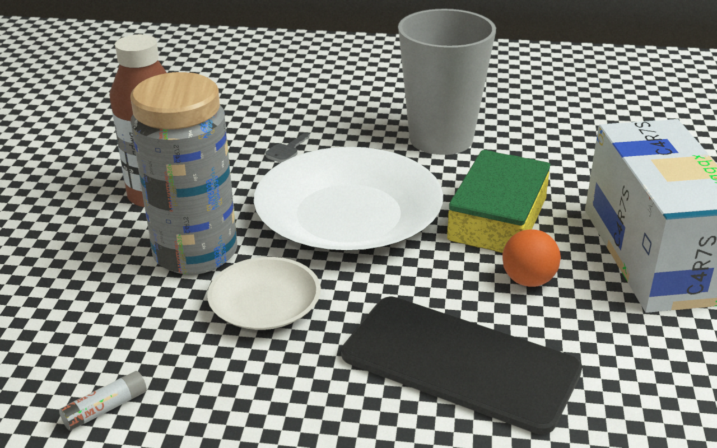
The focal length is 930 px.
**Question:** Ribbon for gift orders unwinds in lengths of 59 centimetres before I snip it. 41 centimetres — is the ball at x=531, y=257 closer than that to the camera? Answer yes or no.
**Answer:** no

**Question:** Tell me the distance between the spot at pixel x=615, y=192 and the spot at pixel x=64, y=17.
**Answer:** 74.8 centimetres

